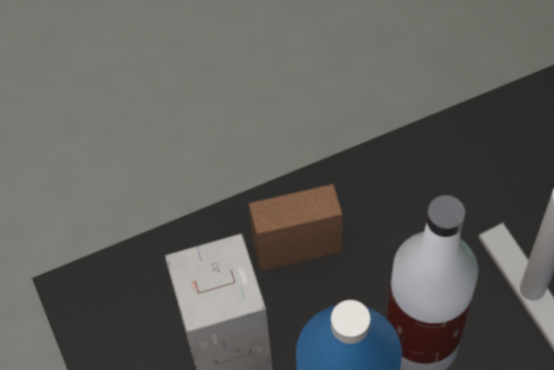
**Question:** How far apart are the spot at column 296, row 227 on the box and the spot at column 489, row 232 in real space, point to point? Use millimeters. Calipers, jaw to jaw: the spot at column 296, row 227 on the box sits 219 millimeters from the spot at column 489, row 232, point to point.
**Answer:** 219mm

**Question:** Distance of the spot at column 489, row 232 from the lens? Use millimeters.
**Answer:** 1336mm

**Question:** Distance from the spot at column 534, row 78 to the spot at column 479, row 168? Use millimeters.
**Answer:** 135mm

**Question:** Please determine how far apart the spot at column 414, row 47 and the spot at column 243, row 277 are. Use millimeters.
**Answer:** 1206mm

